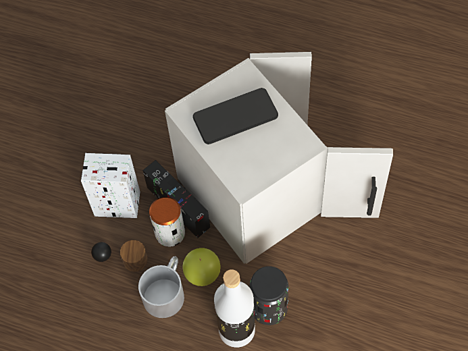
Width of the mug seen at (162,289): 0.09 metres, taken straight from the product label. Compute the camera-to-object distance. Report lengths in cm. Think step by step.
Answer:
True span ~ 9.0 cm (as stated)
Endpoints: (139, 292), (181, 285)
Apparent span = sqrt((181 - 139)**2 + (292 - 285)**2) = 43 px
Focal length ~ 970 px
Distance from the camera = focal length * true span / apparent span = 970 * 9.0 / 43 = 203.0 cm
